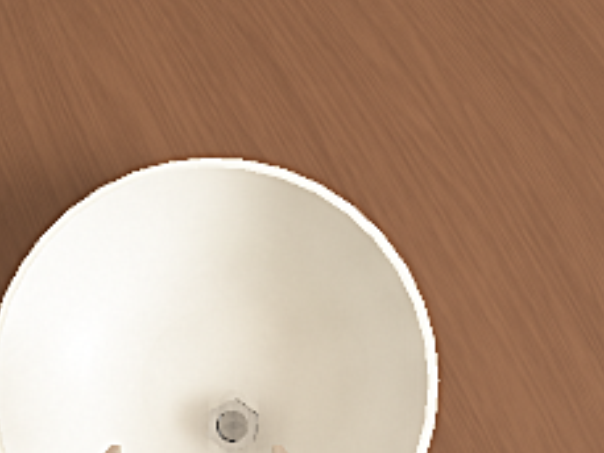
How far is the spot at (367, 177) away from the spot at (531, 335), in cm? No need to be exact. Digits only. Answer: 9
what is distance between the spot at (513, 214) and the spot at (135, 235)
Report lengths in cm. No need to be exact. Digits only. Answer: 14
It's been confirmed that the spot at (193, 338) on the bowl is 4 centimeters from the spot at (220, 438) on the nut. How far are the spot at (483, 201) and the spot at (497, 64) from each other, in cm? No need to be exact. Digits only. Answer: 6
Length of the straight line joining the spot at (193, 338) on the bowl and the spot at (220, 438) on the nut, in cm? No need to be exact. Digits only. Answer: 4
